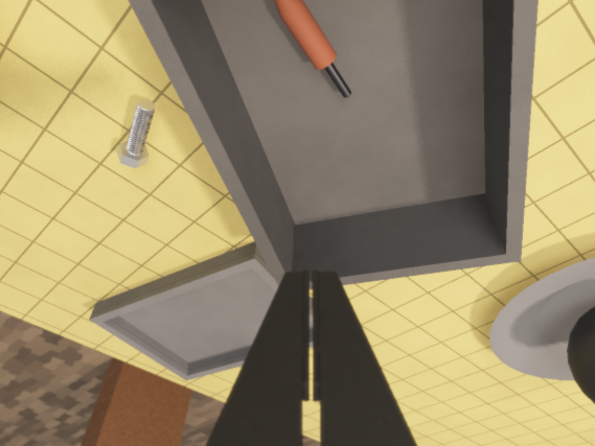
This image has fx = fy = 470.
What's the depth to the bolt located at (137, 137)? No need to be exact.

roughly 22cm

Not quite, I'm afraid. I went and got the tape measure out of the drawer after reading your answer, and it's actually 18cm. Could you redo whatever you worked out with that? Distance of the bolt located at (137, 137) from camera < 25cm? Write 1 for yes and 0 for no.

1

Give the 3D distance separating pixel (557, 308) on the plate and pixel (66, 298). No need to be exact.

roughly 28cm

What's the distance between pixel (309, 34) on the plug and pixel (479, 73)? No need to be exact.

roughly 6cm

